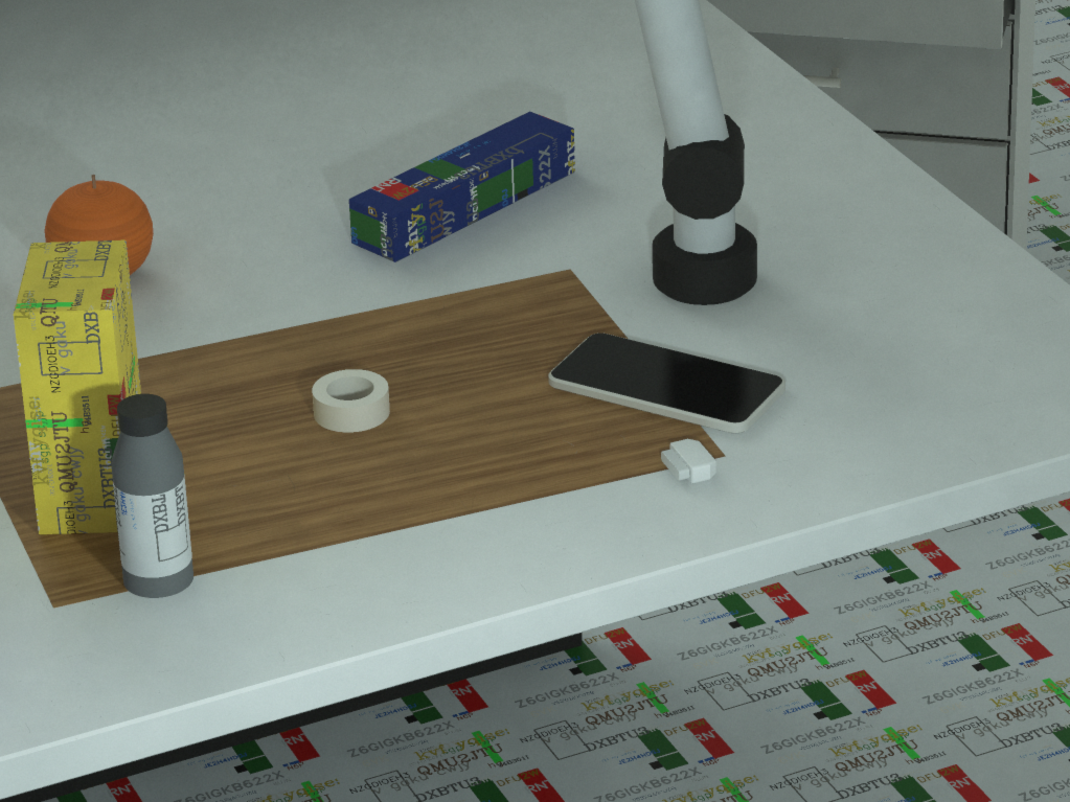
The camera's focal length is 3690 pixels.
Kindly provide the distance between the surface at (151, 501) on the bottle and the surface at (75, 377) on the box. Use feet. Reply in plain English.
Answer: Measured in 3D, the distance from the surface at (151, 501) on the bottle to the surface at (75, 377) on the box is 0.3 feet.
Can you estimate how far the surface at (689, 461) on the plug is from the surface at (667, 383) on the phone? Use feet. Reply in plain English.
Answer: Measured point to point, the surface at (667, 383) on the phone and the surface at (689, 461) on the plug are 0.4 feet apart.
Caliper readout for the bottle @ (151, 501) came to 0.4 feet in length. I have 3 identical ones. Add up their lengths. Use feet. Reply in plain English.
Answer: It works out to 1.2 feet.
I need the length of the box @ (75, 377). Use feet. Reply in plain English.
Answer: The longest visible dimension of the box @ (75, 377) is 0.6 feet.
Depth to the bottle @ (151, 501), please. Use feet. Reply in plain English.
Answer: The depth at the bottle @ (151, 501) is 6.8 feet.
